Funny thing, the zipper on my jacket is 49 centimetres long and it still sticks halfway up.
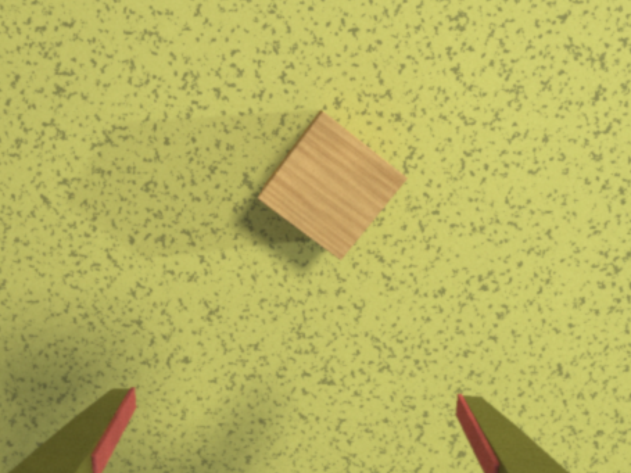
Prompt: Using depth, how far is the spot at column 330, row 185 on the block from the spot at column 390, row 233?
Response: 6.1 centimetres

